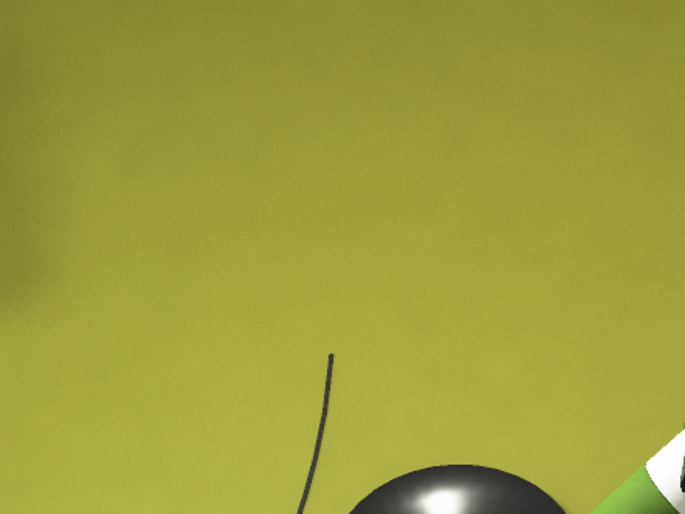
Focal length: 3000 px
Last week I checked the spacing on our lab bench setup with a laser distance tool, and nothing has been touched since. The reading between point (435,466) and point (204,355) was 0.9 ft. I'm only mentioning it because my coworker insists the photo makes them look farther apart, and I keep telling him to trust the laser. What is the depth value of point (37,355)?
Depth: 9.5 ft.
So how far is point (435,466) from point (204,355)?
The stated value is 0.9 ft.
